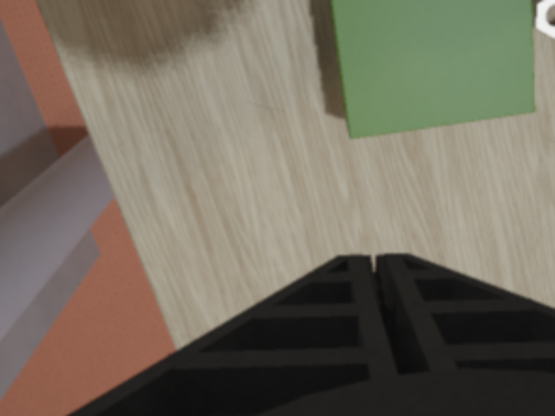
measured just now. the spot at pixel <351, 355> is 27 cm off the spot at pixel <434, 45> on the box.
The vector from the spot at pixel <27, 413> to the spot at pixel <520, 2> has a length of 135.4 cm.
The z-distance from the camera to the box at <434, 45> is 32.1 cm.
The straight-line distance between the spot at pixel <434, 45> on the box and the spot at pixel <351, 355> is 27 cm.
